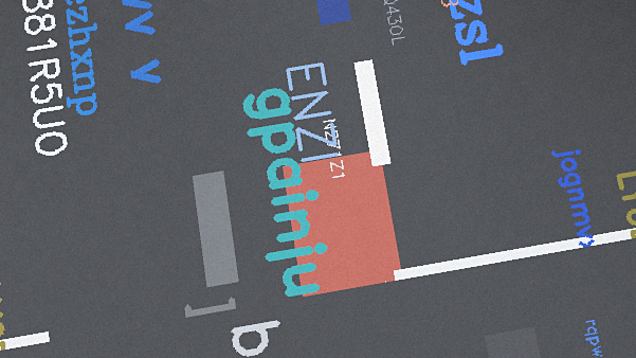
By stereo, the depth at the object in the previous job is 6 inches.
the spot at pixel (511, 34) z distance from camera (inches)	13.7
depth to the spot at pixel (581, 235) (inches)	13
